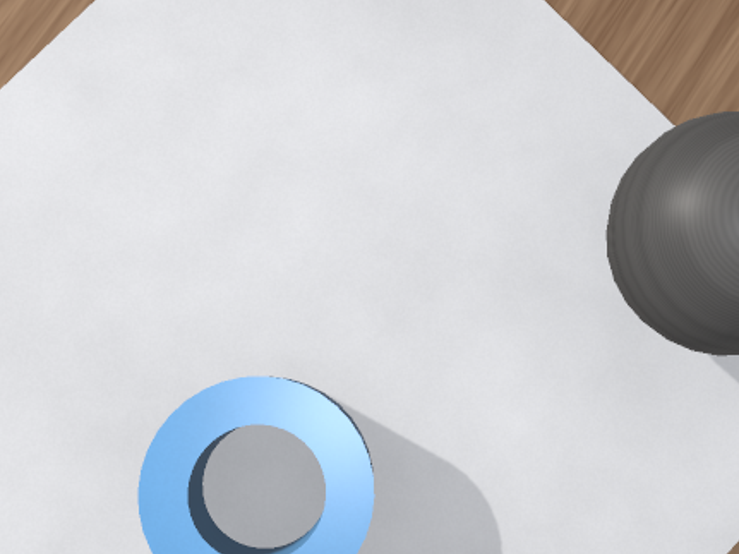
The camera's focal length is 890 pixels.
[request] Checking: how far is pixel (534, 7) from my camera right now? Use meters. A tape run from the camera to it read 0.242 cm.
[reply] About 0.242 m, going by the photo. Is 0.242 cm a typo?
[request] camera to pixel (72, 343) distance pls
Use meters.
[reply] 0.231 m
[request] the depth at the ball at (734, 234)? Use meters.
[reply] 0.179 m
